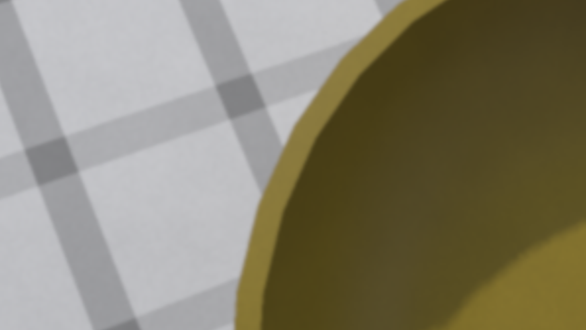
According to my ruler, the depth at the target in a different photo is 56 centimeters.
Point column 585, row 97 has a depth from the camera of 14 centimeters.
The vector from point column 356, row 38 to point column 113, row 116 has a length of 4 centimeters.
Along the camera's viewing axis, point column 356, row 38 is 15 centimeters out.
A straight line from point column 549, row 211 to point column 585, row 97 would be 2 centimeters long.
